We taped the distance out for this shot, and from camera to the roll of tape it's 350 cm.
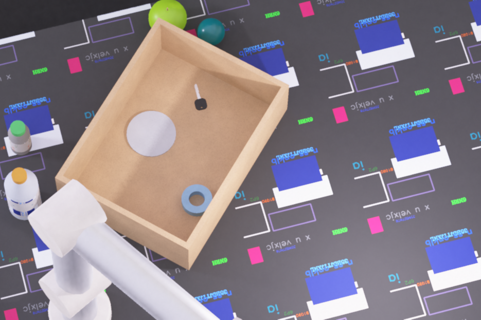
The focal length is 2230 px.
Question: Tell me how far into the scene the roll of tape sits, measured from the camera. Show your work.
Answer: Distance = 350.0 cm (from the question)
There's nothing to calculate: the depth is 350.0 cm.
